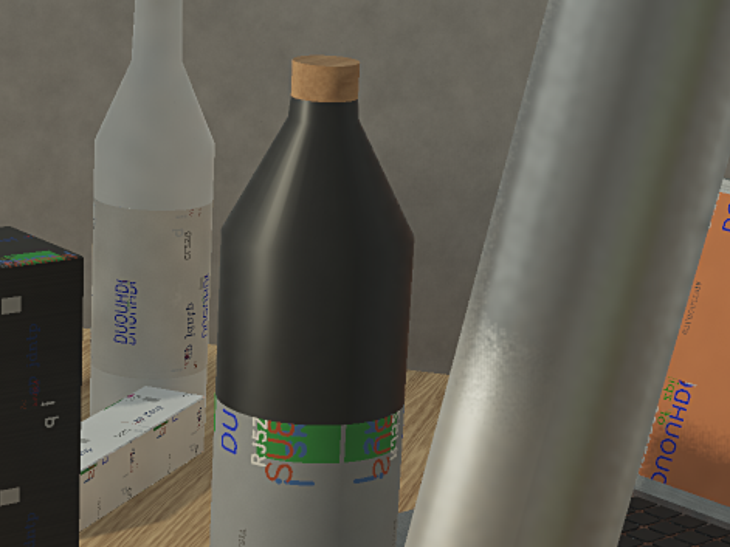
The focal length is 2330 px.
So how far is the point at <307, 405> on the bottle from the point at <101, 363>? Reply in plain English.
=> The vector from the point at <307, 405> on the bottle to the point at <101, 363> has a length of 480 mm.
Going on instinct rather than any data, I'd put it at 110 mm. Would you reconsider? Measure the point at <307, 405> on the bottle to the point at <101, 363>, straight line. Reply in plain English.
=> The Euclidean distance from the point at <307, 405> on the bottle to the point at <101, 363> measures 480 mm.
